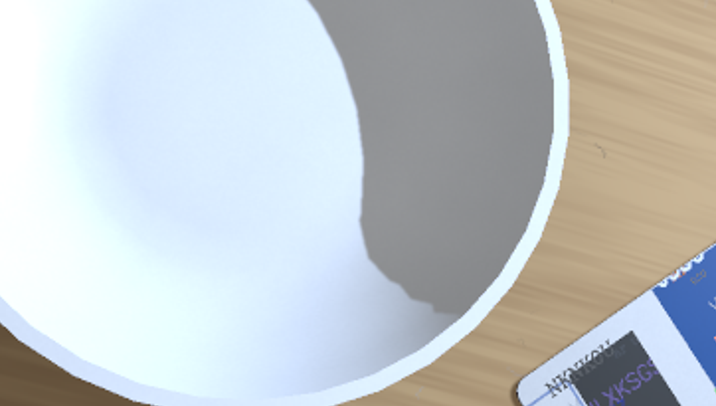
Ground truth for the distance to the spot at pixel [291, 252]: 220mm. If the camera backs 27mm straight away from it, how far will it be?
247mm
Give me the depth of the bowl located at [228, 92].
224mm
